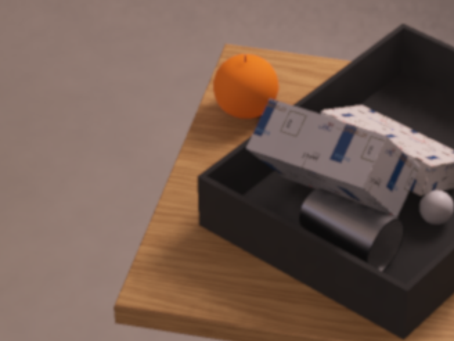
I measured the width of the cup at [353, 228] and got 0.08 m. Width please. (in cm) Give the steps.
Real size ≈ 8.0 cm (as stated)
No estimate is needed, so the answer is 8.0 cm.
